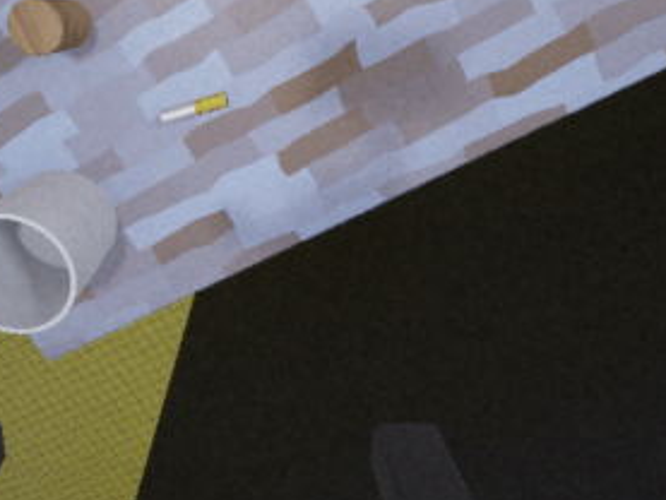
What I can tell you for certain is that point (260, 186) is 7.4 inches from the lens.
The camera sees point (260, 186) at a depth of 7.4 inches.
